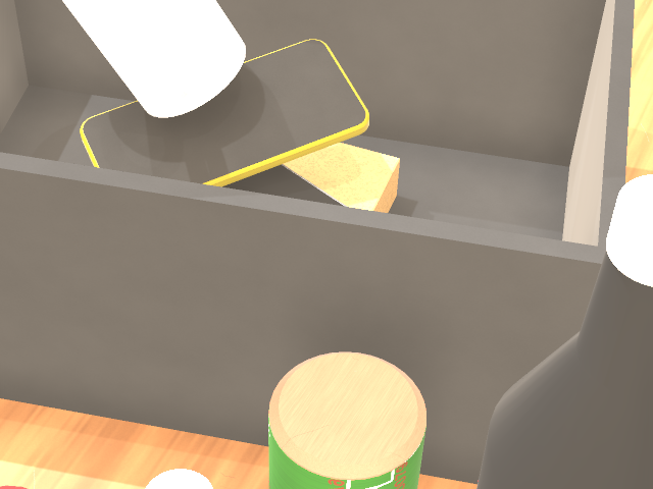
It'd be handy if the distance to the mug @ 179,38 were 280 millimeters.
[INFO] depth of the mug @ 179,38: 686 millimeters.
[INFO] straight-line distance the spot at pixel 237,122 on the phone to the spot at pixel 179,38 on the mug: 69 millimeters.
